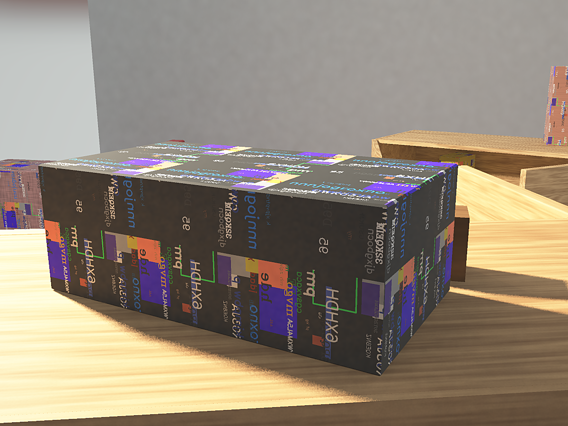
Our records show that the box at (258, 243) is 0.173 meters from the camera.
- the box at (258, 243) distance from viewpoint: 0.173 meters
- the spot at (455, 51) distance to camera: 2.884 meters
